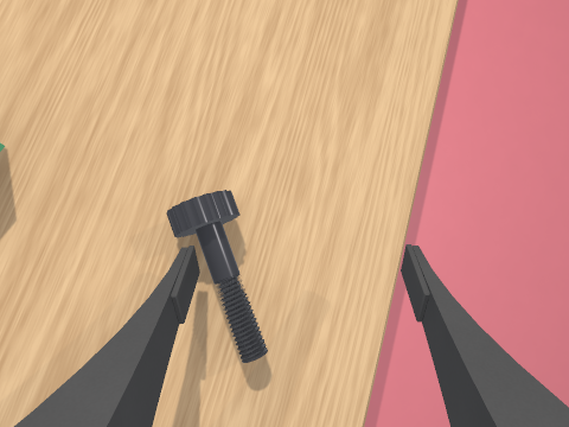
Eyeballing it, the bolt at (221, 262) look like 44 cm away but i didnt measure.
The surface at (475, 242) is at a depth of 100.1 cm.
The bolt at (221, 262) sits 15.6 cm from the camera.
